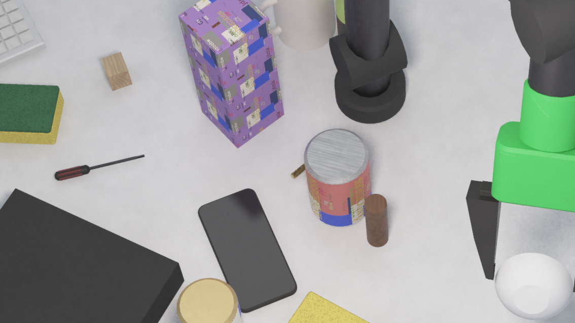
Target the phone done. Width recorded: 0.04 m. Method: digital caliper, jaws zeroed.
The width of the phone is 0.04 m.
